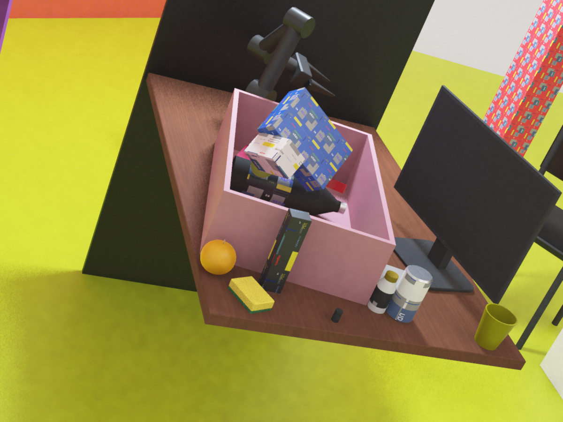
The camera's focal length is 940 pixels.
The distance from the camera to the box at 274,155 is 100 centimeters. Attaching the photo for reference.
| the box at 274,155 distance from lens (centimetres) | 100 |
